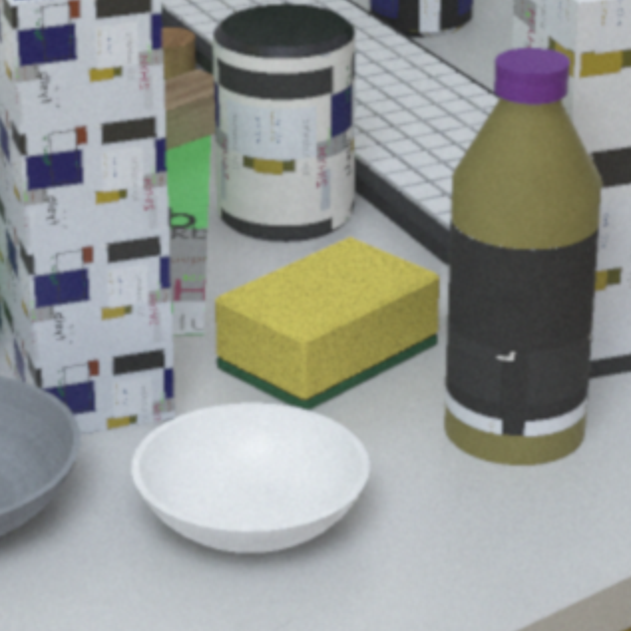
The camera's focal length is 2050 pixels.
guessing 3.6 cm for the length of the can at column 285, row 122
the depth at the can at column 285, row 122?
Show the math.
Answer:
Physical size ≈ 12.5 cm
Edge pixels: (284, 4), (284, 241)
Size in the image = 241 - 4 = 237 px
Distance from the camera = focal length * physical size / size in the image = 2050 * 12.5 / 237 = 108.1 cm
